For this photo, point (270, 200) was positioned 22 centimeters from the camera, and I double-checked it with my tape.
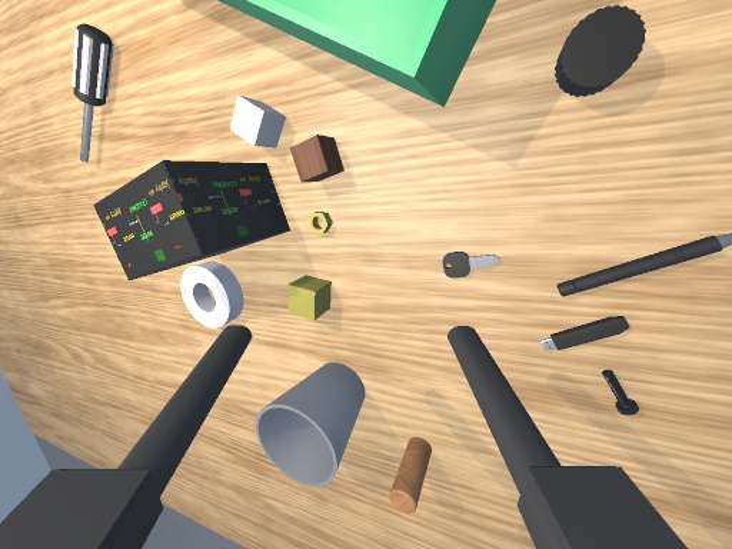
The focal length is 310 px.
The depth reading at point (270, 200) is 22 centimeters.
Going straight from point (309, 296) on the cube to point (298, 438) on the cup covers 11.3 centimeters.
